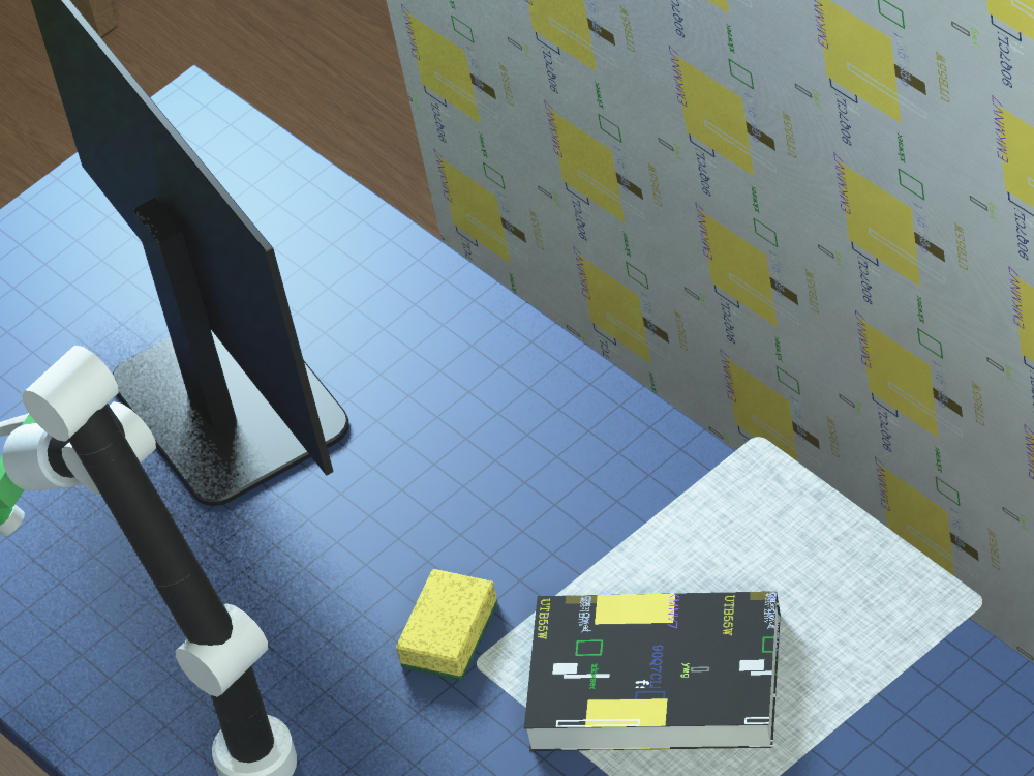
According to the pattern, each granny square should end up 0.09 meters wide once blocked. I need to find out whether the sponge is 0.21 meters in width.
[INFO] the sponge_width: 0.07 meters
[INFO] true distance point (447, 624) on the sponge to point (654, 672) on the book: 0.21 meters
